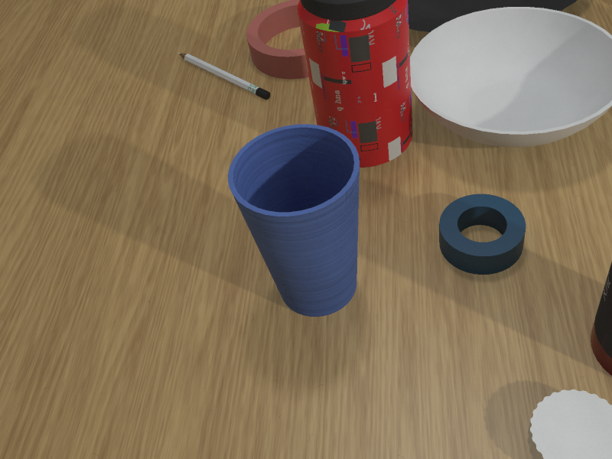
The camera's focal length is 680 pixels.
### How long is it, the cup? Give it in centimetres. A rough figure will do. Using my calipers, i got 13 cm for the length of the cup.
13 cm

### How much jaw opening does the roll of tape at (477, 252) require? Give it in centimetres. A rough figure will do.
6 cm

